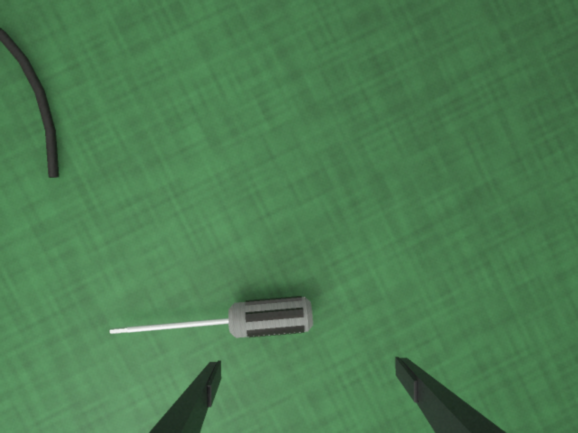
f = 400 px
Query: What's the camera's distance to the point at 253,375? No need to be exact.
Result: Around 24 centimeters.
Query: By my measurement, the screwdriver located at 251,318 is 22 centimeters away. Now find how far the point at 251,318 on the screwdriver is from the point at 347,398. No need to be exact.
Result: It comes to 8 centimeters.
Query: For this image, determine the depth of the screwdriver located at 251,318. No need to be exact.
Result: I'll go with the given 22 centimeters.
